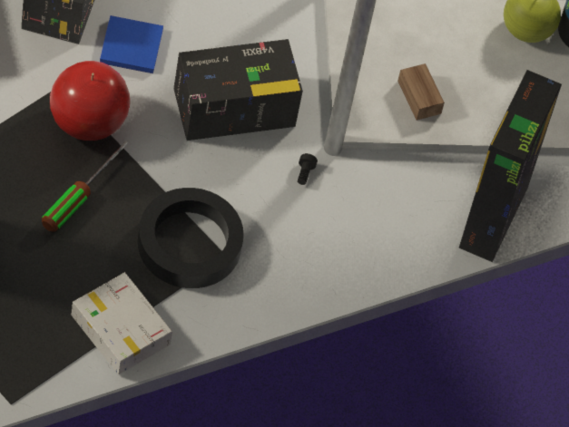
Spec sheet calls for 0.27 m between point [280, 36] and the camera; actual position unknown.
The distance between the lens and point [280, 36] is 3.37 m.
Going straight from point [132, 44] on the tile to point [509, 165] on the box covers 0.47 m.
